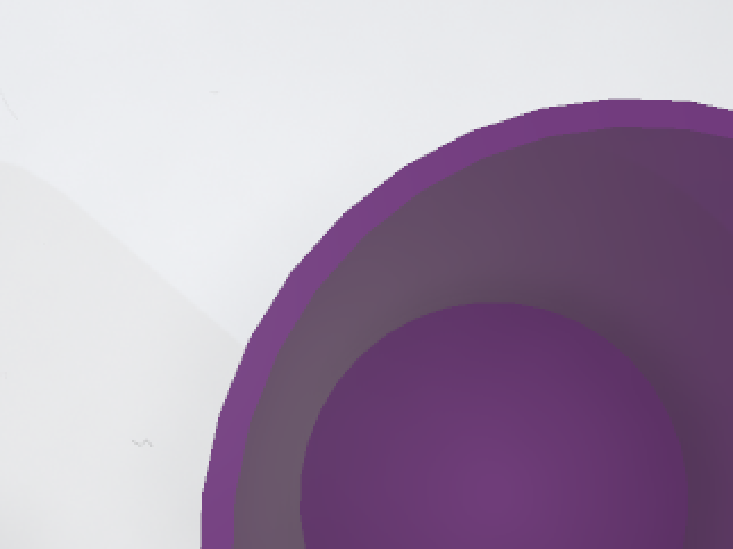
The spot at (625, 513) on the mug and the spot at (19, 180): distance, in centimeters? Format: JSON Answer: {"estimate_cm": 14.6}
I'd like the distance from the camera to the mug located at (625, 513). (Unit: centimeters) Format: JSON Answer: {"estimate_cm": 19.2}
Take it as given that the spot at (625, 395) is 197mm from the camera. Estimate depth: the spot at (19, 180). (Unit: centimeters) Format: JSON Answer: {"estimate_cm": 20.9}
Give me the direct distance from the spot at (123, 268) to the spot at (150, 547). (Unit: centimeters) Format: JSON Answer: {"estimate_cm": 5.9}
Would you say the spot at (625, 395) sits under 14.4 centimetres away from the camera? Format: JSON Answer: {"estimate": false}
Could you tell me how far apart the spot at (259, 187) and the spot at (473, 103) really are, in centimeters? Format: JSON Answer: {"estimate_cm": 5.1}
